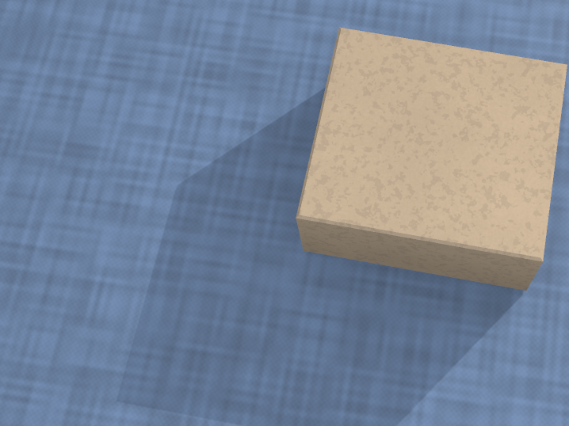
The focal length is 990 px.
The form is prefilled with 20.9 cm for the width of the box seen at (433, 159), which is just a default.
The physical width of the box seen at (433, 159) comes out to 6.9 cm.
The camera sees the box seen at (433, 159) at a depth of 28.3 cm.
